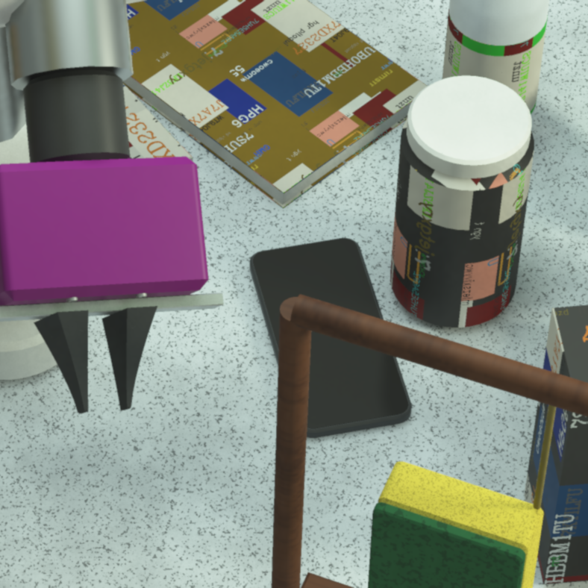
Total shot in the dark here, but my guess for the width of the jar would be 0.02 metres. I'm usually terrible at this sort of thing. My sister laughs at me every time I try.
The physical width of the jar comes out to 0.08 metres.
